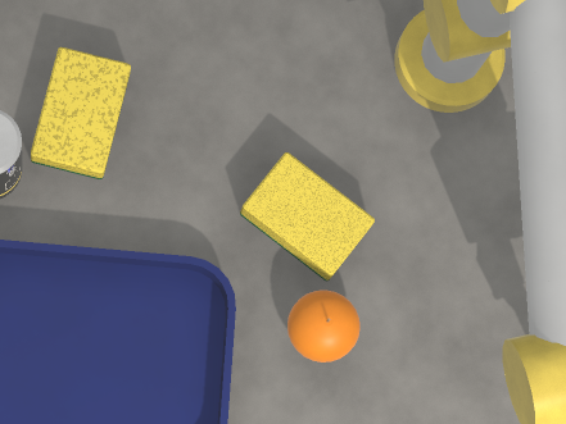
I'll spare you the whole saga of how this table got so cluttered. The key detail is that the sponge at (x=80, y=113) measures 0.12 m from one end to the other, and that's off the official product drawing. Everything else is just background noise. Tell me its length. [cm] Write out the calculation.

True size = 12.0 cm (as stated)
There's nothing to calculate: the length is 12.0 cm.
